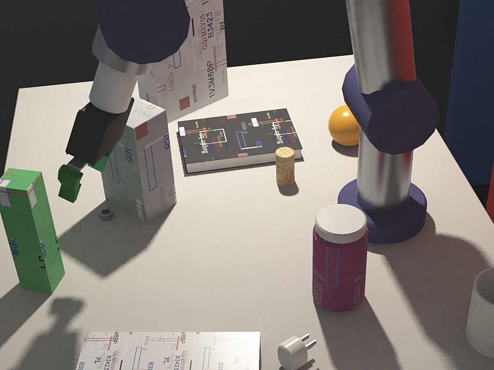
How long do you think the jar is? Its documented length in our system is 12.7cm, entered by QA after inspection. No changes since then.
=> 12.7cm
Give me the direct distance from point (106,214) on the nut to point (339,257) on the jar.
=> 36.1cm
